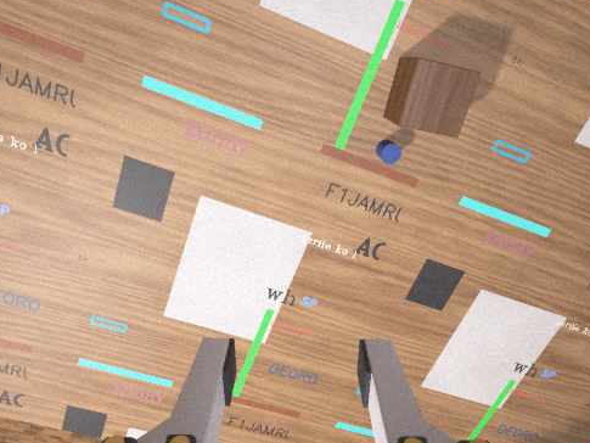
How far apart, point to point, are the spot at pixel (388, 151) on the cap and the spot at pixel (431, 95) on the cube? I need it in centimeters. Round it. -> 6 centimetres
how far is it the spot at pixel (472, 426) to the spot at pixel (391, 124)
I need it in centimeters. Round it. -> 39 centimetres
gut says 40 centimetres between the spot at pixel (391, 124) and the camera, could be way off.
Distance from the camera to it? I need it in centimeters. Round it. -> 37 centimetres
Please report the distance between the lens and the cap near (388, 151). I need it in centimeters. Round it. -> 36 centimetres
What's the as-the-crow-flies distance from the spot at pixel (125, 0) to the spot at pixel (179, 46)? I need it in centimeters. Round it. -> 5 centimetres
